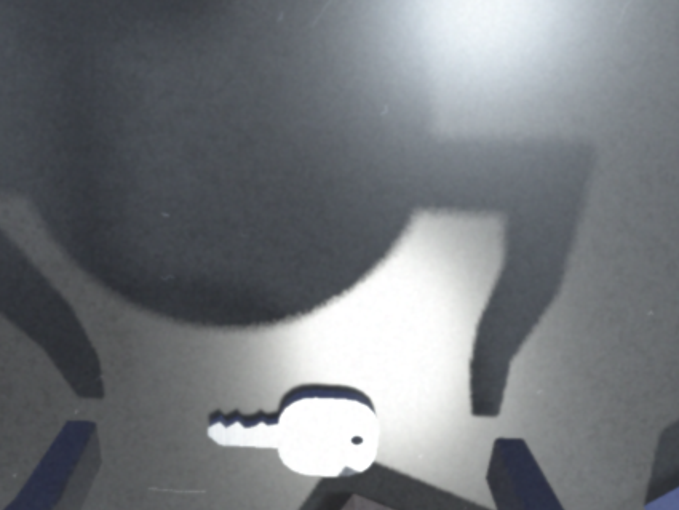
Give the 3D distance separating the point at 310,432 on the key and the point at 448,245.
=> I'd say 2.4 in.
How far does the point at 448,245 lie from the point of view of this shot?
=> Estimated at 5.5 in.
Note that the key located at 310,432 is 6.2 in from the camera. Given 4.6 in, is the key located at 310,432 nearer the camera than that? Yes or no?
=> no
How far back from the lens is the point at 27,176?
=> The depth is 5.1 in.
